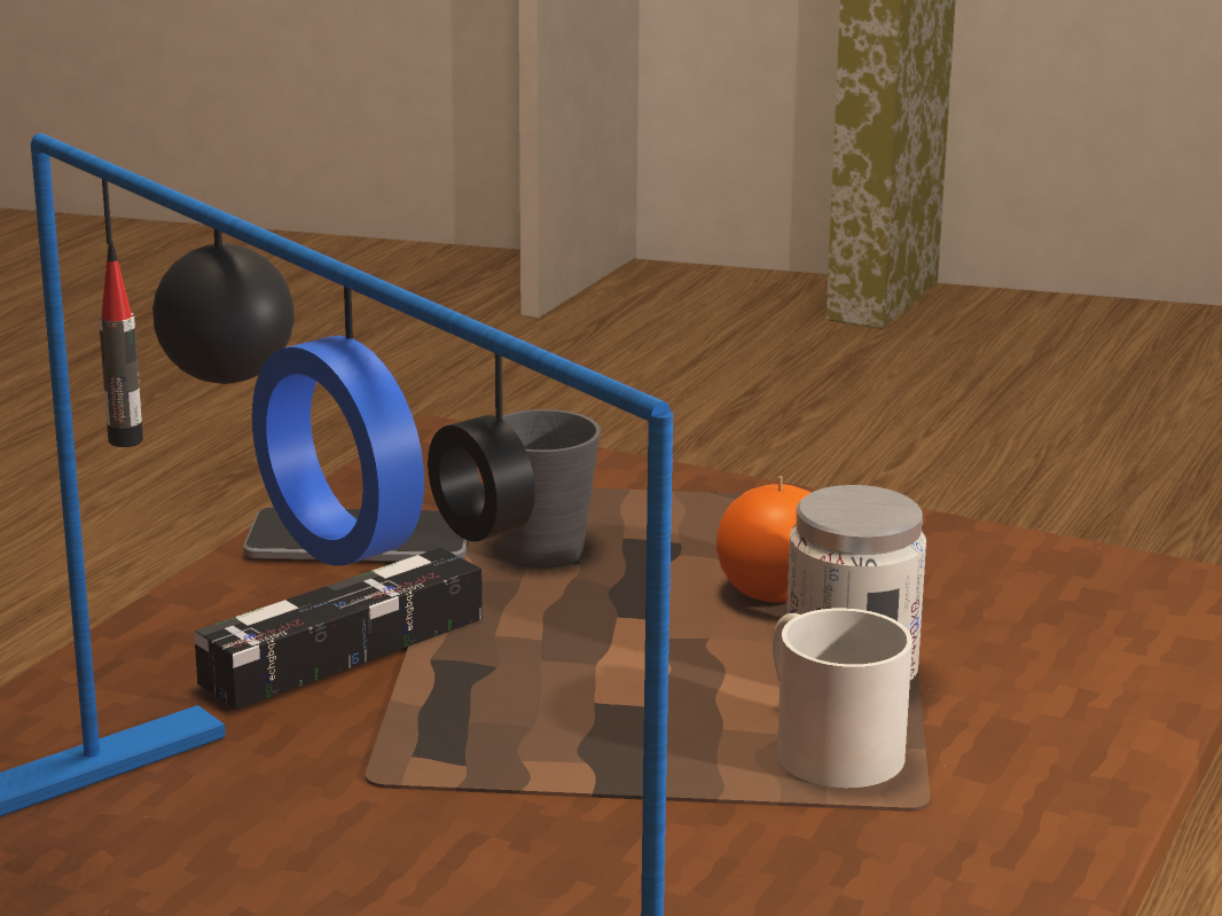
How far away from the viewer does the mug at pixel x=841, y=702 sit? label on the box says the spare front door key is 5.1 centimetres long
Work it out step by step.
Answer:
Real span ≈ 10.9 cm
Opposite edges: (842, 609), (842, 787)
Span in the image = 787 - 609 = 178 px
Focal length ≈ 2360 px
Distance from the camera = focal length · real span / span in the image = 2360 · 10.9 / 178 = 144.5 cm
